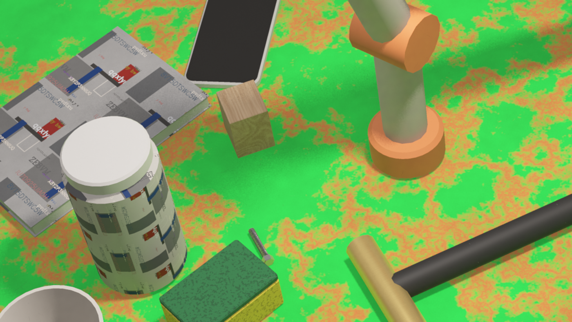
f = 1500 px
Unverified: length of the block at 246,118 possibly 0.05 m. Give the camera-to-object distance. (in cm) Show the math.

True size: about 6.4 cm
Endpoints: (235, 86), (257, 151)
Size in pixels = sqrt((257 - 235)^2 + (151 - 86)^2) = 69 px
Depth = focal length * true size / size in pixels = 1500 * 6.4 / 69 = 139.1 cm
